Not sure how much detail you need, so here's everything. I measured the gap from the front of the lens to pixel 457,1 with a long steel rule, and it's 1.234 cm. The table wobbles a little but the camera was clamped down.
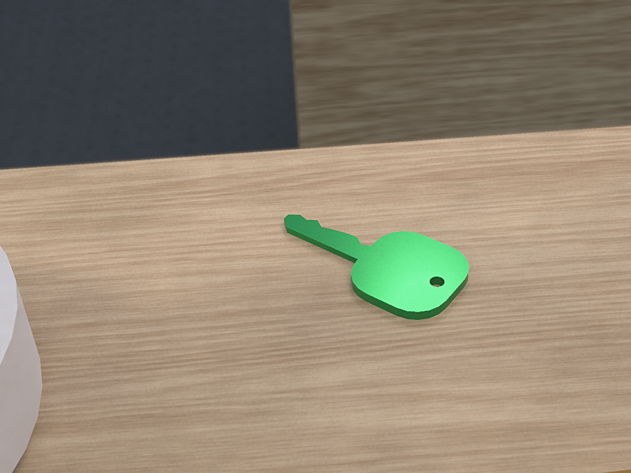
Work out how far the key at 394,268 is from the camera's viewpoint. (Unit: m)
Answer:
Estimated at 0.289 m.
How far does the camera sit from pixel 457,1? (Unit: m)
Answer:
I think there's been a mix-up: it looks like 1.234 m, not 1.234 cm.
